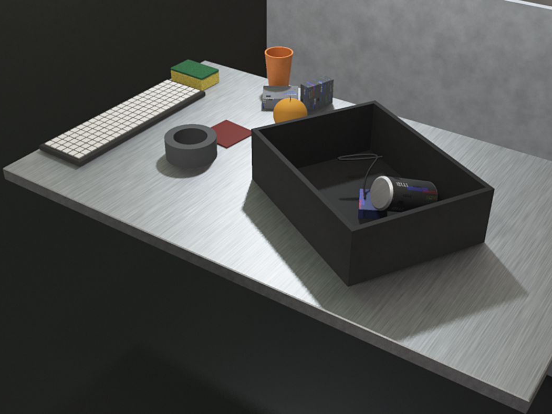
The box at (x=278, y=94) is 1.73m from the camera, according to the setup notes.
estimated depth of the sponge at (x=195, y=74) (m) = 1.8
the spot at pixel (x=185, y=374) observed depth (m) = 2.16
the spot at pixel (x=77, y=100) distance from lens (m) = 3.59
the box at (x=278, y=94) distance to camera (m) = 1.73
